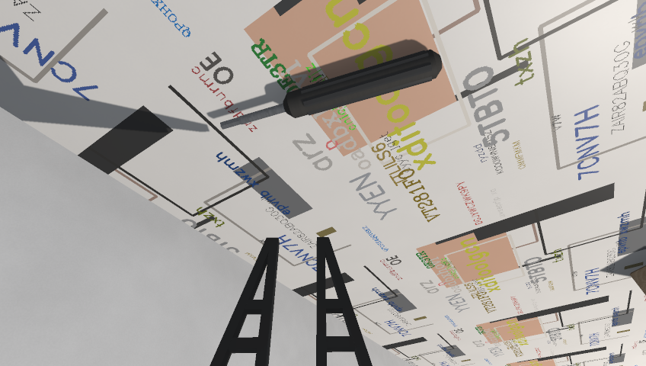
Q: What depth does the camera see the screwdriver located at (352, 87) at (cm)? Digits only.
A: 13.4
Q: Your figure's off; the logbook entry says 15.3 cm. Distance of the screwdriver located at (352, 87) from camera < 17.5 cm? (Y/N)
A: Y
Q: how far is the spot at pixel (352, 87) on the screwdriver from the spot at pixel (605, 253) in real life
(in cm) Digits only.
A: 31.1
